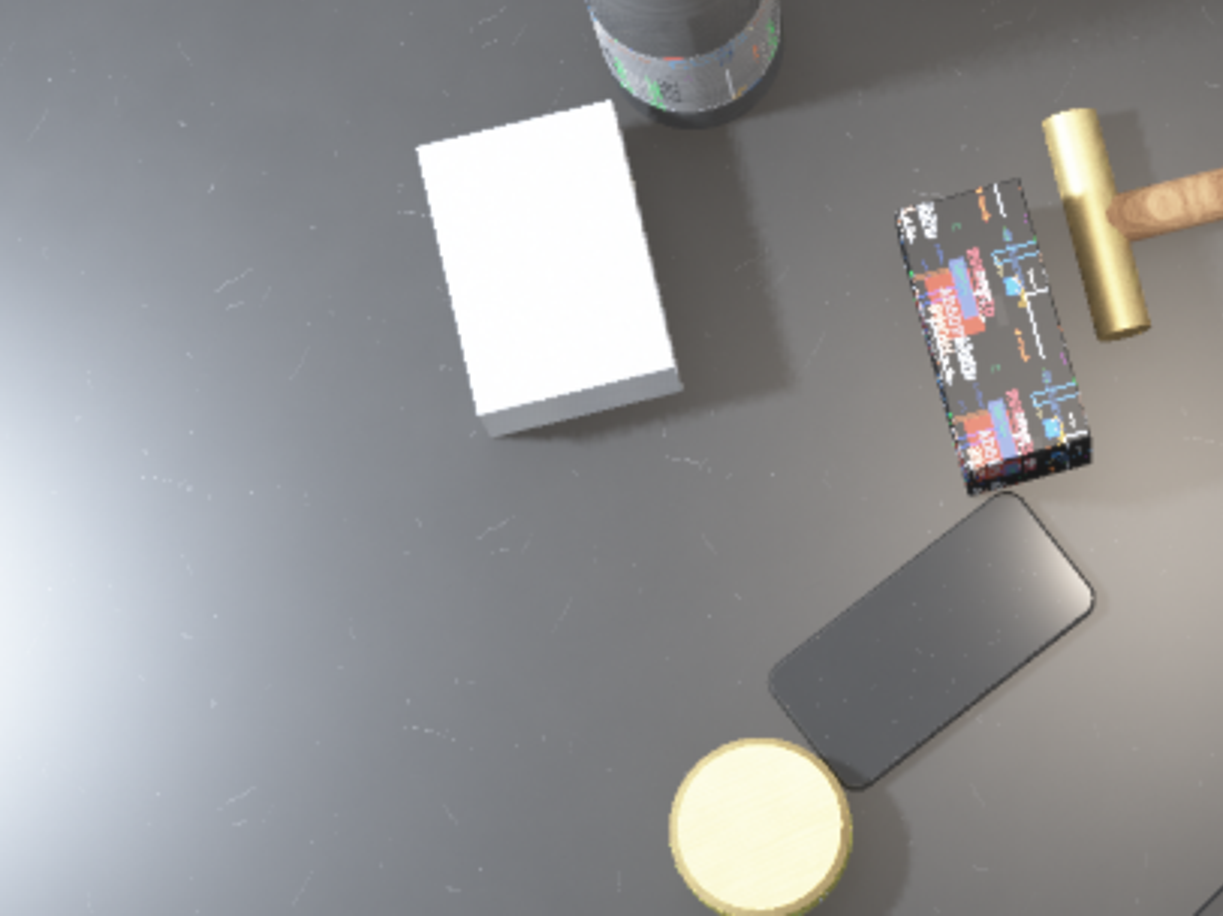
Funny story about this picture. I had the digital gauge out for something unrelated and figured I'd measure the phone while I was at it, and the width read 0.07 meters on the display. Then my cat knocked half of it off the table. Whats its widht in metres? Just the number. 0.07
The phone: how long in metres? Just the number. 0.15
